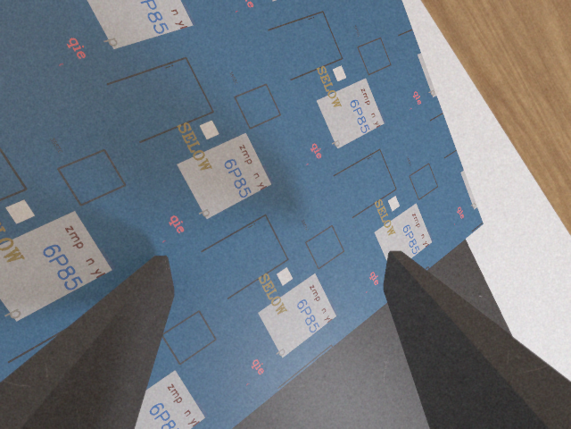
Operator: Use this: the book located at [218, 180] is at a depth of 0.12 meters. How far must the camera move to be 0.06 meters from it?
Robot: 0.06 meters
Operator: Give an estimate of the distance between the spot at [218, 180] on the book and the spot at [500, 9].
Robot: Approximately 0.559 meters
